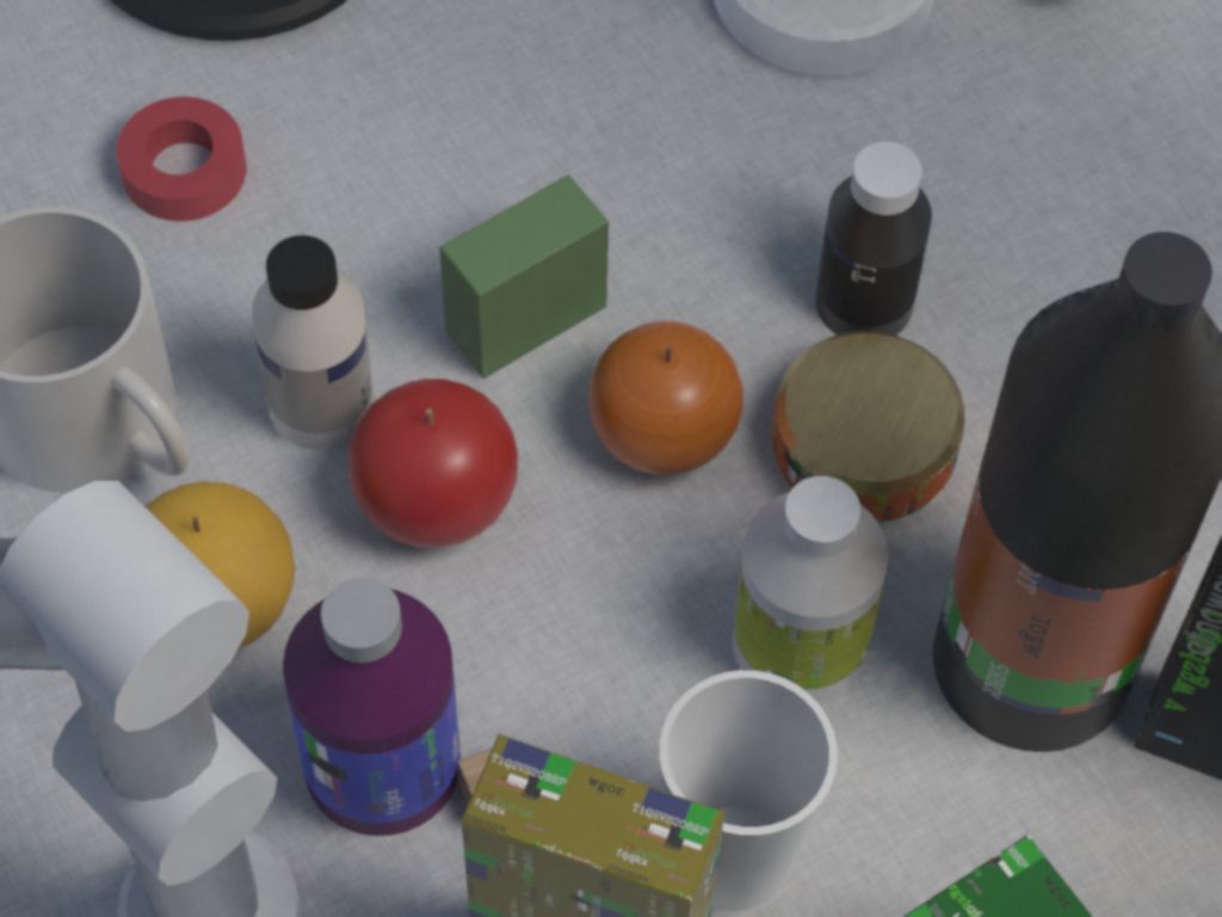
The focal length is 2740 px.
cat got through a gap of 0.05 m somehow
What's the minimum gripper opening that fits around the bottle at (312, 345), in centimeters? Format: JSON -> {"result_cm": 4.7}
